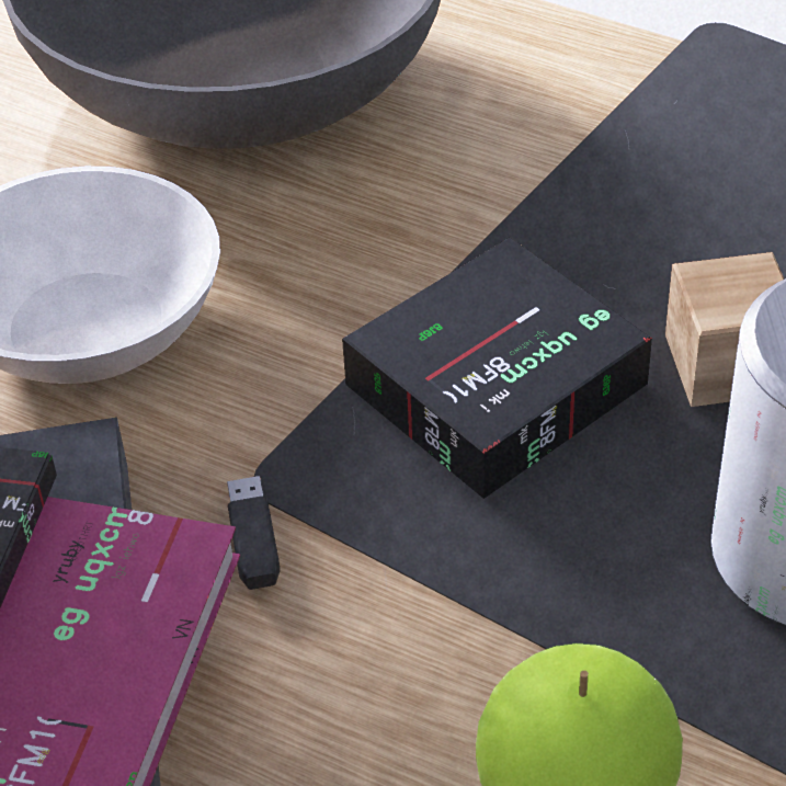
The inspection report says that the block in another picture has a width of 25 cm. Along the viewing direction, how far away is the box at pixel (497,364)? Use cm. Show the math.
Real size: about 9.2 cm
Edges: (399, 428), (590, 294)
Size in pixels = sqrt((590 - 399)^2 + (428 - 294)^2) = 233 px
Focal length: about 1790 px
Depth = focal length * real size / size in pixels = 1790 * 9.2 / 233 = 70.7 cm
